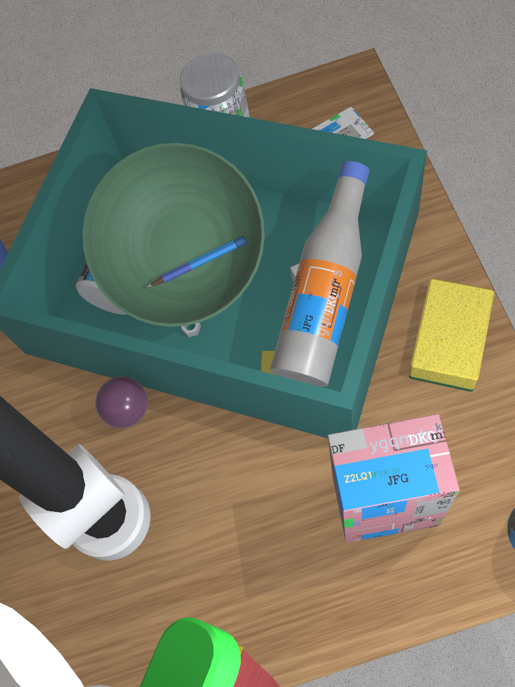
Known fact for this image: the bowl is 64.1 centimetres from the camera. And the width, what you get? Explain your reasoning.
Distance from the camera = 64.1 cm, as given
Endpoints: (92, 194), (253, 274)
Size in pixels = √((253 − 92)² + (274 − 194)²) = 180 px
Focal length ≈ 760 px
Physical size = distance from the camera × size in pixels ÷ focal length = 64.1 × 180 ÷ 760 = 15.2 cm
